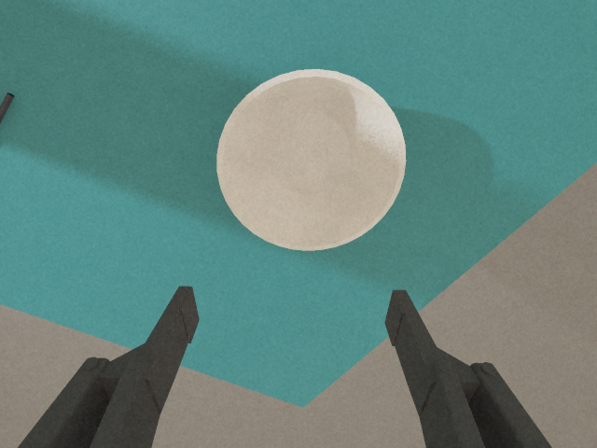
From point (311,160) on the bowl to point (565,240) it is 66.9 inches.
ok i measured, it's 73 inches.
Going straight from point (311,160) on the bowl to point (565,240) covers 73 inches.
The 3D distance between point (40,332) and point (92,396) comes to 89.8 inches.
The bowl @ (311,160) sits 7.9 inches from the camera.
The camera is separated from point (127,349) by 72.8 inches.
